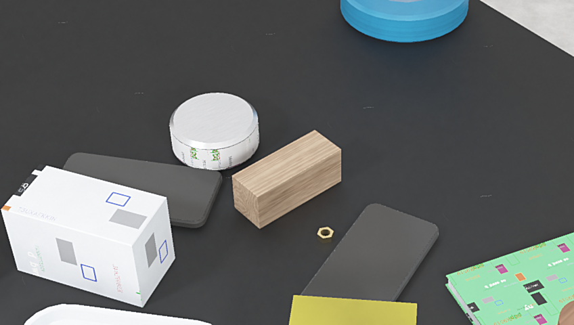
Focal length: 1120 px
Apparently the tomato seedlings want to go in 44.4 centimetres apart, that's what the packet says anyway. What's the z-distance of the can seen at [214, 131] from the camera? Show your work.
Physical size ≈ 8.3 cm
Opposite edges: (171, 135), (258, 128)
Size in pixels = √((258 − 171)² + (135 − 128)²) = 87 px
Depth = focal length × physical size / size in pixels = 1120 × 8.3 / 87 = 106.9 cm
